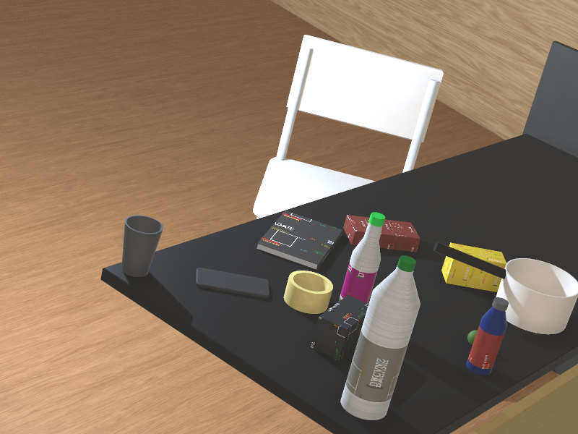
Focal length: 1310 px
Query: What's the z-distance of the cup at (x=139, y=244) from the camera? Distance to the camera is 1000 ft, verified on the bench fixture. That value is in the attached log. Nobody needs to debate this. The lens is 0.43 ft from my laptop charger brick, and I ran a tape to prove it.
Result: About 8.6 ft, going by the photo. Is 1000 ft a typo?
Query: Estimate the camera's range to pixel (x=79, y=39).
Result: roughly 19.3 ft
